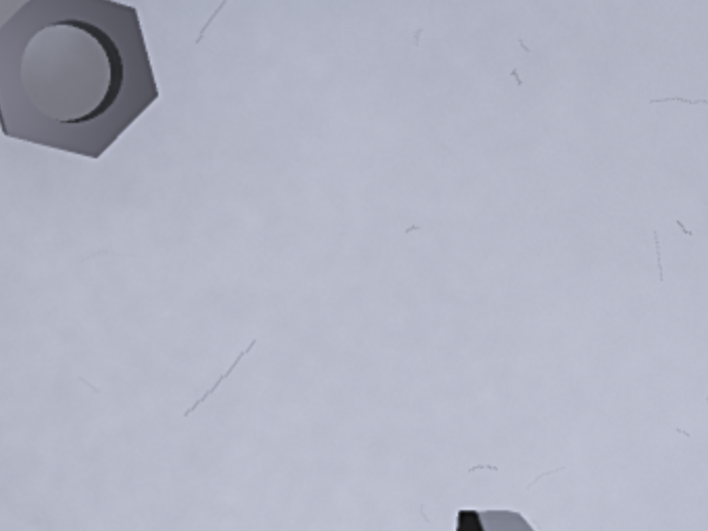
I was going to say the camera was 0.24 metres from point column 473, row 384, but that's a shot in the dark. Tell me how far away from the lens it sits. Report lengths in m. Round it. 0.22
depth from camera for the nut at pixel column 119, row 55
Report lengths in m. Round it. 0.17
